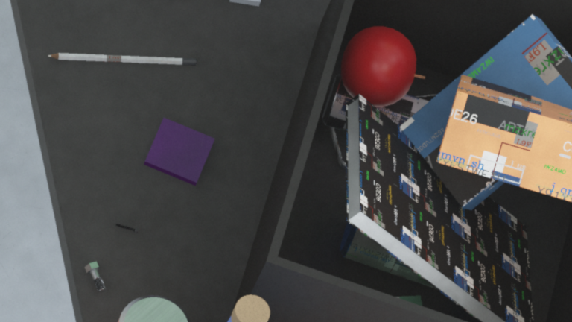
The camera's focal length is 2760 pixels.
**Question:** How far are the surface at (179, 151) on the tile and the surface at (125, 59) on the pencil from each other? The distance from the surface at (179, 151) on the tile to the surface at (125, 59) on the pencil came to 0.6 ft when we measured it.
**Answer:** 0.6 ft.

